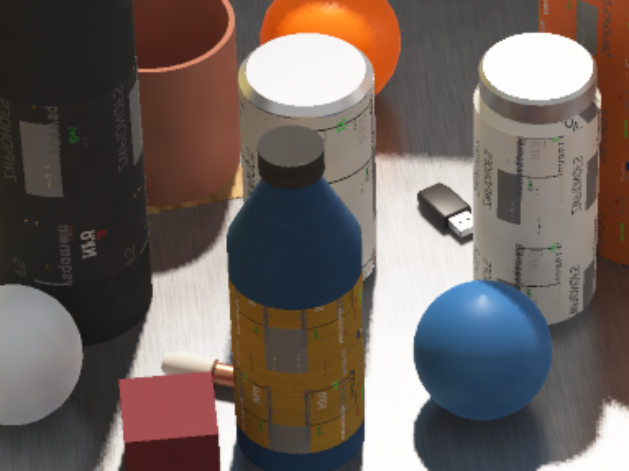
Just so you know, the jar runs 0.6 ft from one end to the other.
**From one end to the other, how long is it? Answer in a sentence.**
It's 0.6 ft, as stated.

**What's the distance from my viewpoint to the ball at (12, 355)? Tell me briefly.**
Depth: 7.4 ft.

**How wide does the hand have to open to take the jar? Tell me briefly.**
0.3 ft

